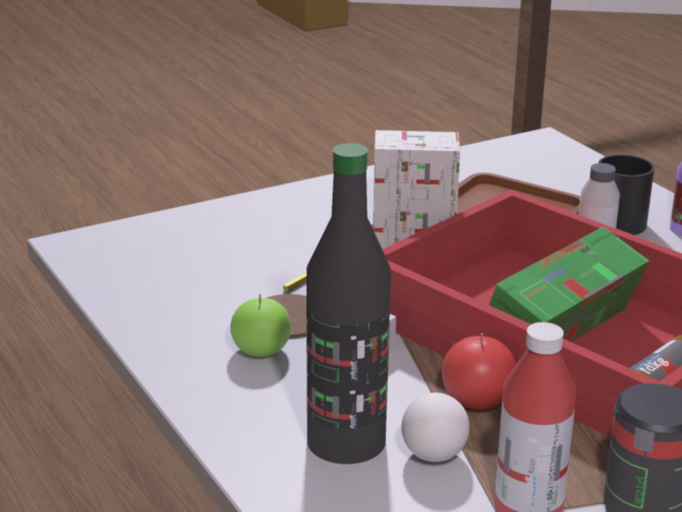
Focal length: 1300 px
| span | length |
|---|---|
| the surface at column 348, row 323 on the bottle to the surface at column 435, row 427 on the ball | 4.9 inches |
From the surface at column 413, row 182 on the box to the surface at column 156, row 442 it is 37 inches.
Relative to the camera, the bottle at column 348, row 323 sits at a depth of 43.1 inches.
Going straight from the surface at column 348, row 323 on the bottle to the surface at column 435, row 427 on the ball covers 4.9 inches.
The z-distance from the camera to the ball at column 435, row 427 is 44.5 inches.
